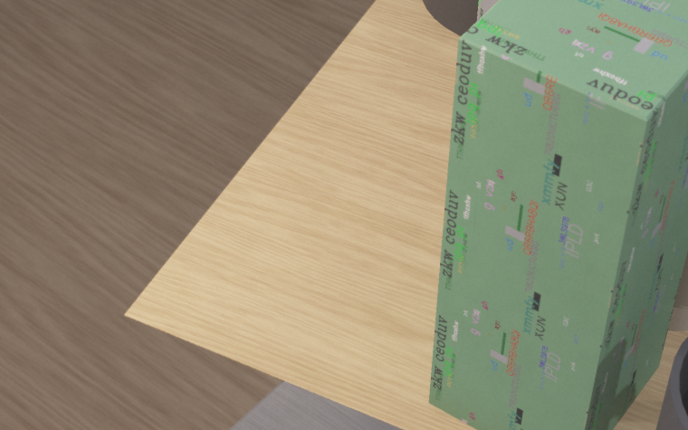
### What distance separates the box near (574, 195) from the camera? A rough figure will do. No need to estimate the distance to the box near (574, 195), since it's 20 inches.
20 inches

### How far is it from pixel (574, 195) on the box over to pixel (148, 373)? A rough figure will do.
49 inches

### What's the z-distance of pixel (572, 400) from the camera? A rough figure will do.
23 inches

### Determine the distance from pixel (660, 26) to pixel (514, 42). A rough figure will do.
2 inches

